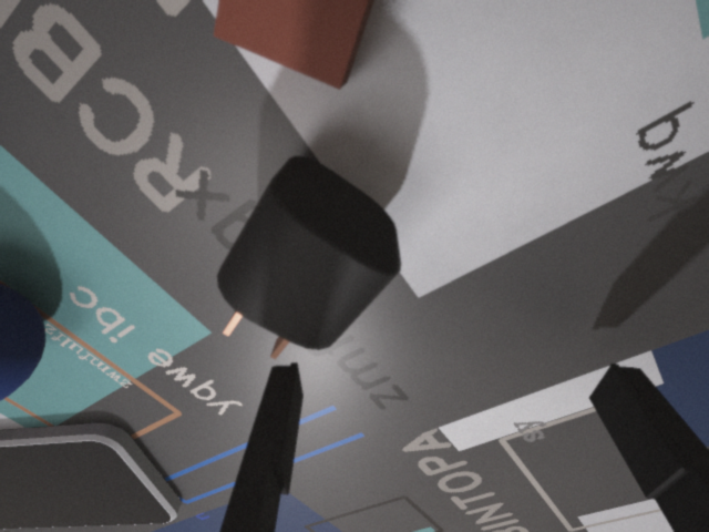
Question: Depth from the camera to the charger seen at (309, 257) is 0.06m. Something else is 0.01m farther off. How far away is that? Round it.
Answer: 0.07m

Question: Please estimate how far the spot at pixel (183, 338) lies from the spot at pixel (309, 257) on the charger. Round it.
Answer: about 0.08m

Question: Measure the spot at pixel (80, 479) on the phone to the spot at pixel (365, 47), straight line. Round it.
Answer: about 0.2m

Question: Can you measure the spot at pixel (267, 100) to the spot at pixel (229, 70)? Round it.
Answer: about 0.01m

